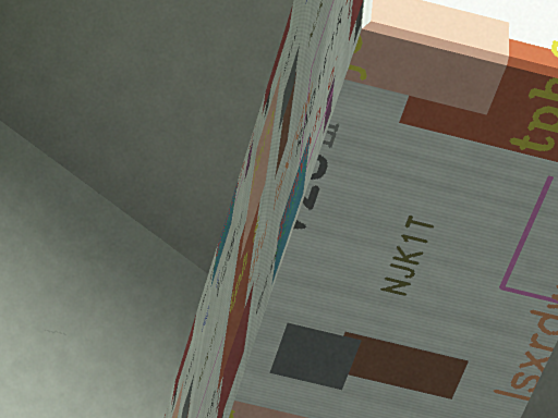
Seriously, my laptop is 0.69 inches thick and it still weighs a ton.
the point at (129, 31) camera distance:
18 inches
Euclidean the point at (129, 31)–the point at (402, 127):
8 inches
